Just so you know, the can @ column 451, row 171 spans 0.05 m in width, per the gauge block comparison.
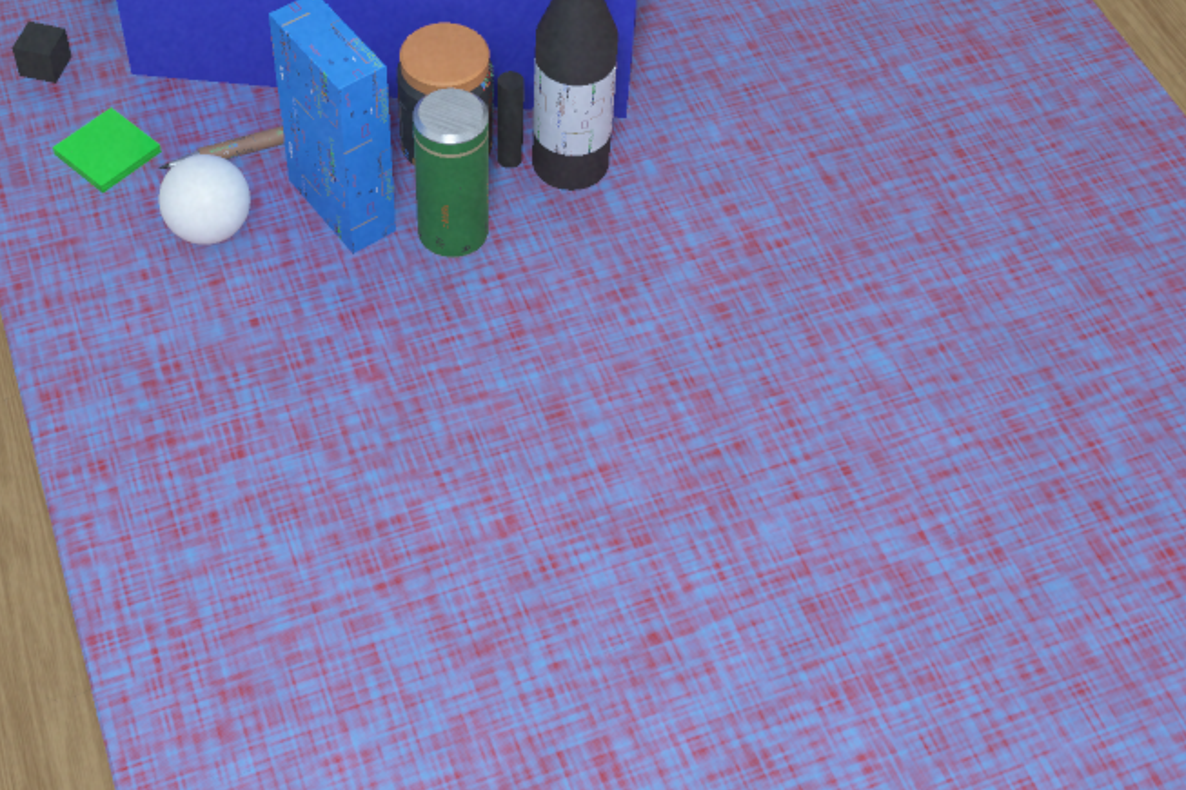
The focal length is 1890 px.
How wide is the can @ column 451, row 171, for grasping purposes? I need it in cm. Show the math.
True span = 5.0 cm (as stated)
There's nothing to calculate: the width is 5.0 cm.
